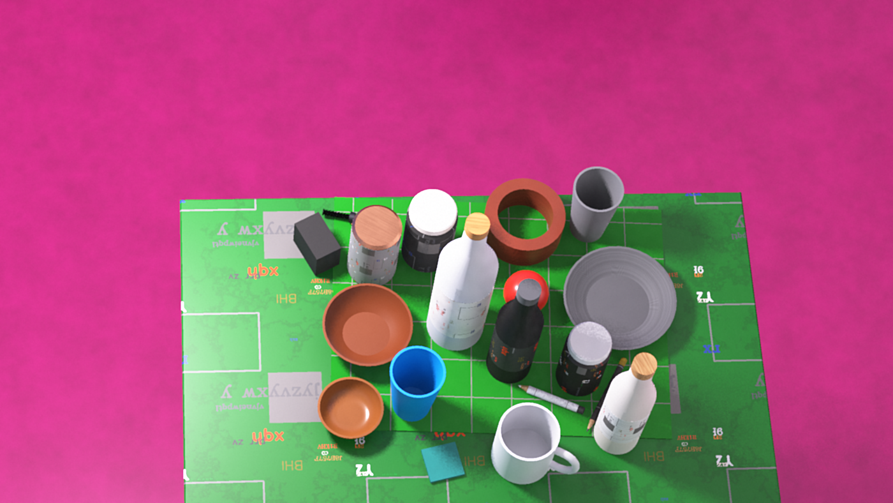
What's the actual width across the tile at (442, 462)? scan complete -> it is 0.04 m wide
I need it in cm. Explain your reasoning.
Actual size = 4.0 cm (given)
No estimate is needed, so the answer is 4.0 cm.
